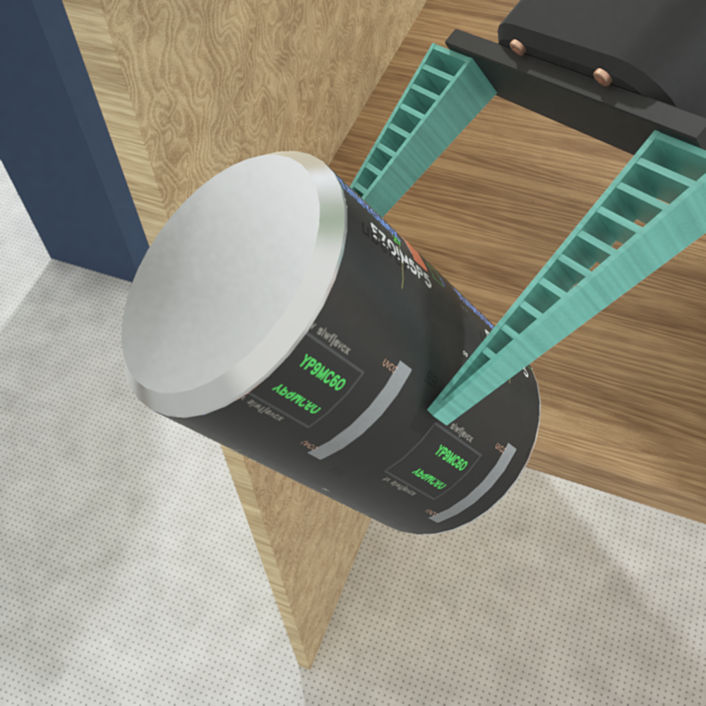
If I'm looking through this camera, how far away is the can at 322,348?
175 millimetres

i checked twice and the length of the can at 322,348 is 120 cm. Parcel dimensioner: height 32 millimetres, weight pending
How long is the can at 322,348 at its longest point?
I think there's been a mix-up: it looks like 125 millimetres, not 120 cm.

